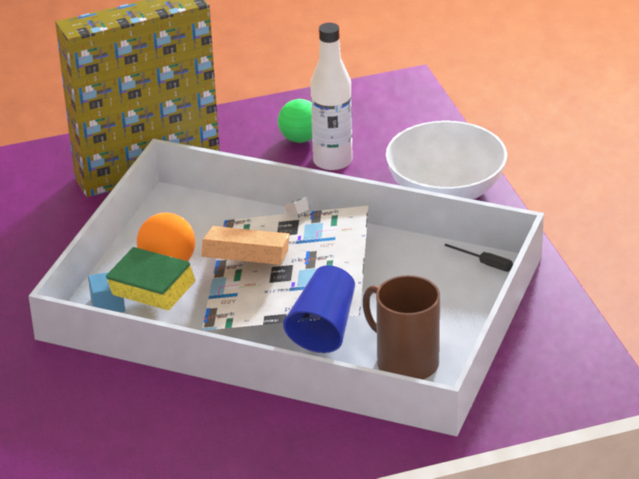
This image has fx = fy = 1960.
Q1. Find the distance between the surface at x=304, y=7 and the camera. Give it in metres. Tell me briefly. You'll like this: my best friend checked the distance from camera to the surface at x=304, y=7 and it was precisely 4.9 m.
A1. 4.9 m, going by the figure you gave.

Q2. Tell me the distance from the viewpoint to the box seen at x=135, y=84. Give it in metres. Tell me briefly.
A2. Depth: 2.9 m.

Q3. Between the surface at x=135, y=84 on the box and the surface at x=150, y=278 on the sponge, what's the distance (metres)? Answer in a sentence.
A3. I get 0.4 m.

